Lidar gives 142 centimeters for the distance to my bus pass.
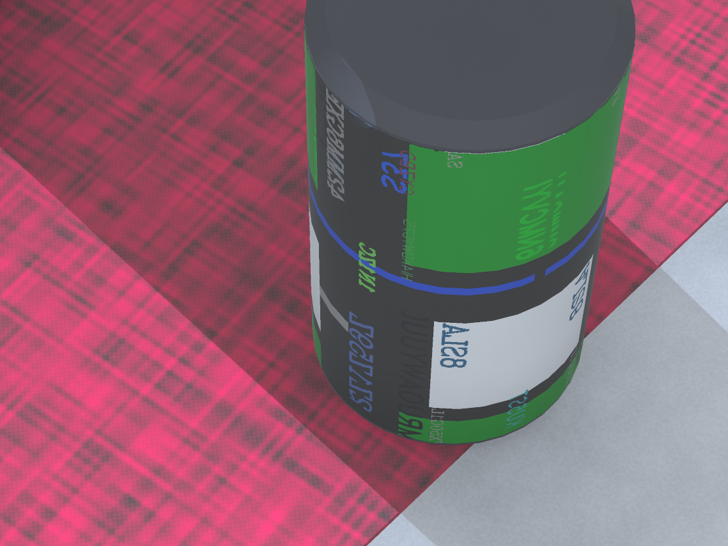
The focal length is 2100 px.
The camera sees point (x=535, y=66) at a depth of 41 centimeters.
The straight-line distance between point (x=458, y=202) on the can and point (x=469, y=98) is 2 centimeters.
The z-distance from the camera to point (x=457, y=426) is 49 centimeters.
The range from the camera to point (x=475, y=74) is 40 centimeters.
